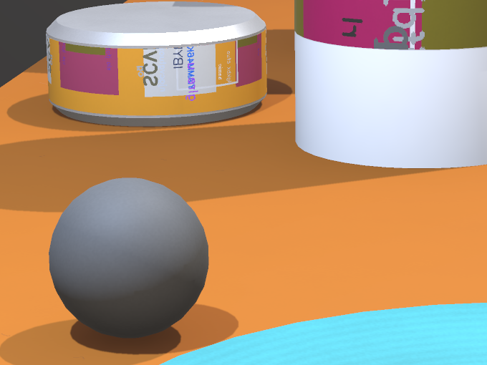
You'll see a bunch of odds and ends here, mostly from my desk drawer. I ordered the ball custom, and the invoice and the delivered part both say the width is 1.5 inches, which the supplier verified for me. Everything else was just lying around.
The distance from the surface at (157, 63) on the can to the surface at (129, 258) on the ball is 10.1 inches.
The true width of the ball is 1.5 inches.
